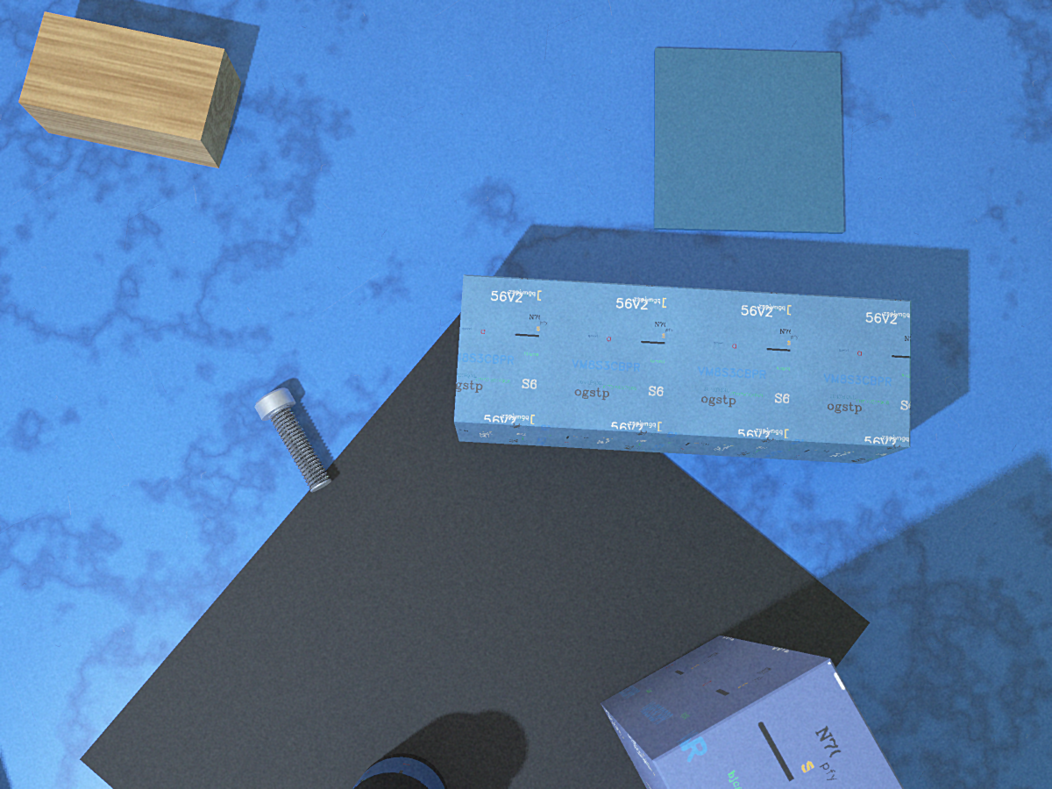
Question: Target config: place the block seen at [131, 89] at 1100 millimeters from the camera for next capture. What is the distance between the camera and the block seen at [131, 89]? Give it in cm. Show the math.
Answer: Real span: about 9.9 cm
Endpoints: (28, 68), (233, 111)
Apparent span = sqrt((233 - 28)^2 + (111 - 68)^2) = 209 px
Focal length: about 1250 px
Depth = focal length * real span / apparent span = 1250 * 9.9 / 209 = 59.2 cm
